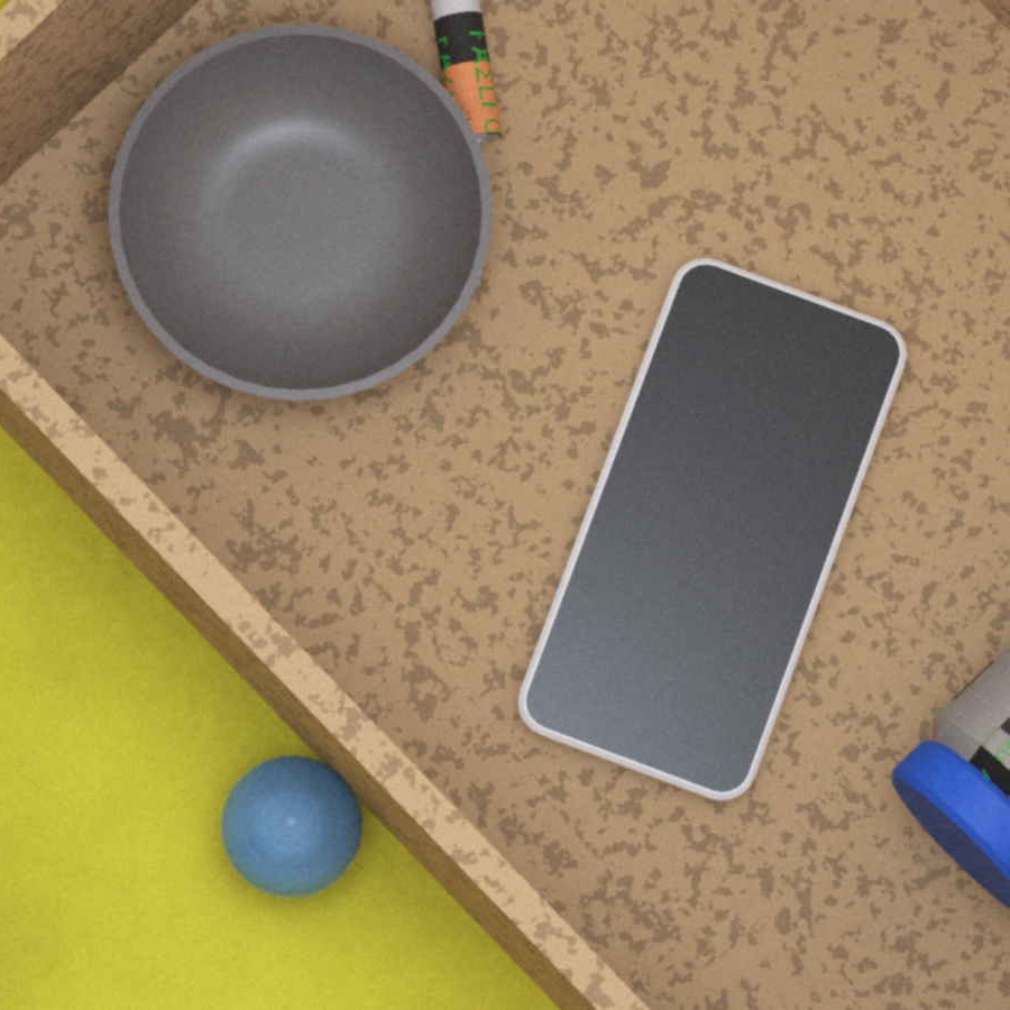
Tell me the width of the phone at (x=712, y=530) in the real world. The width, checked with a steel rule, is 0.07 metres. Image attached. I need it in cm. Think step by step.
Actual size ~ 7.0 cm (given)
There's nothing to calculate: the width is 7.0 cm.
